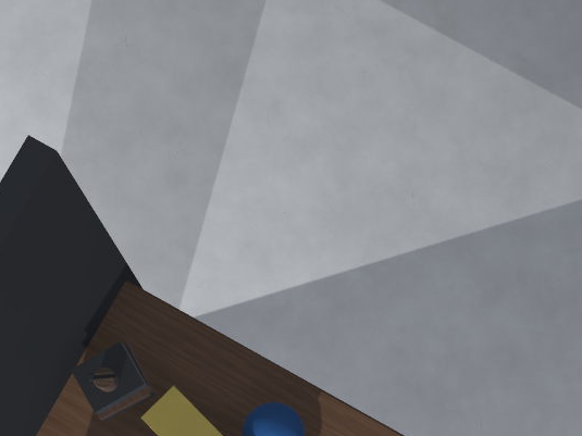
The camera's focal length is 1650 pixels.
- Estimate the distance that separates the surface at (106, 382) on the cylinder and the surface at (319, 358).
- ~0.81 meters
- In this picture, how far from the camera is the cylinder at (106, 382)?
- ~1.39 meters
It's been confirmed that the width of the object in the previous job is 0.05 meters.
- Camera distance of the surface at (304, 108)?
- ~2.24 meters
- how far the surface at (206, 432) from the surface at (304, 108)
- ~0.86 meters
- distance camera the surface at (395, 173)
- ~2.22 meters
